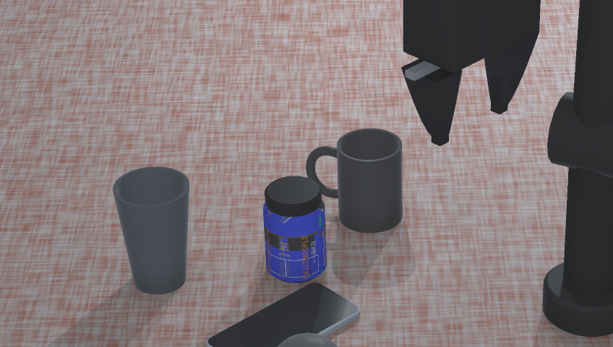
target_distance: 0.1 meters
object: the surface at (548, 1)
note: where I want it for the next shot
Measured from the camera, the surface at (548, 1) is 2.29 meters away.
